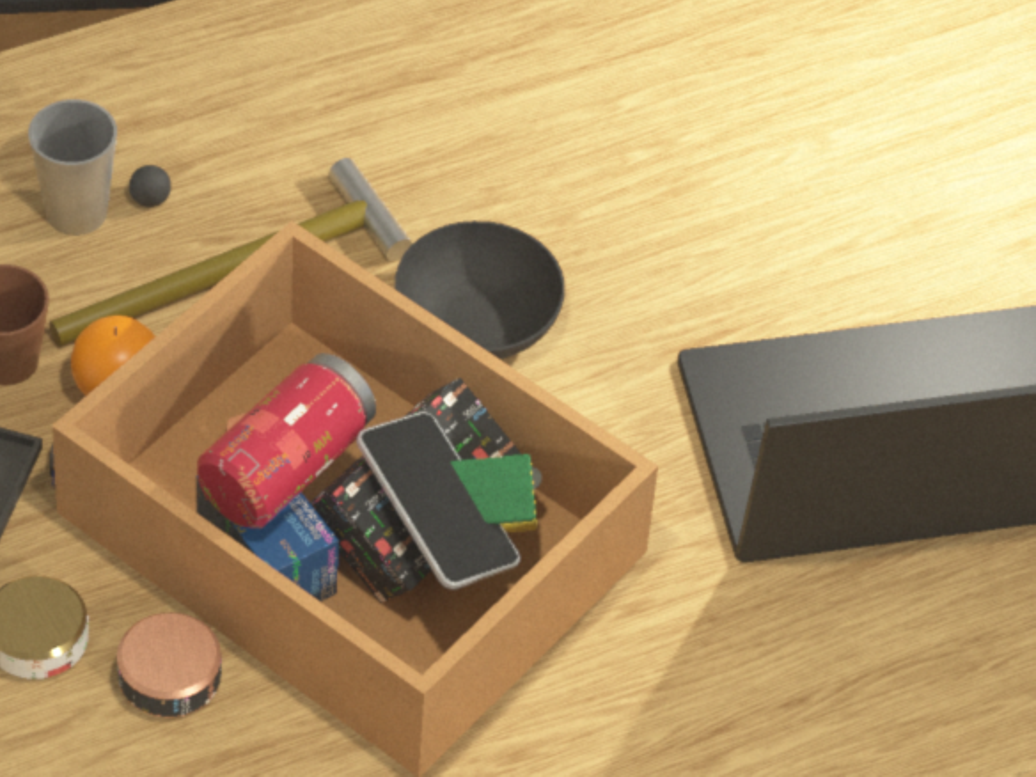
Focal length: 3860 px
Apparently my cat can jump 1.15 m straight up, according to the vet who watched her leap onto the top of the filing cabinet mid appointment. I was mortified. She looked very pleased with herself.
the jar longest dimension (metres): 0.16
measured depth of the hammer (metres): 3.42
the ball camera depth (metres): 3.47
